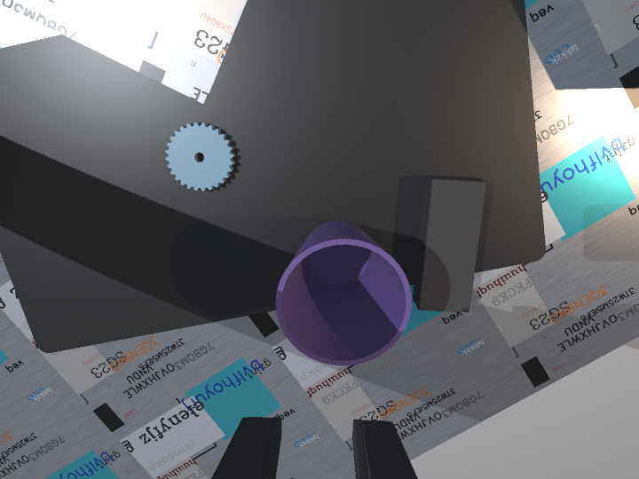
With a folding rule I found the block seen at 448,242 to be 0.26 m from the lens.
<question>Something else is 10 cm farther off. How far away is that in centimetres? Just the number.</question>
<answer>36</answer>
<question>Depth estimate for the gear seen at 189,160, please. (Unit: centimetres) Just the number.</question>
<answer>26.1</answer>
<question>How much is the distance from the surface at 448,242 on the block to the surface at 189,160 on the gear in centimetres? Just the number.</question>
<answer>15.1</answer>
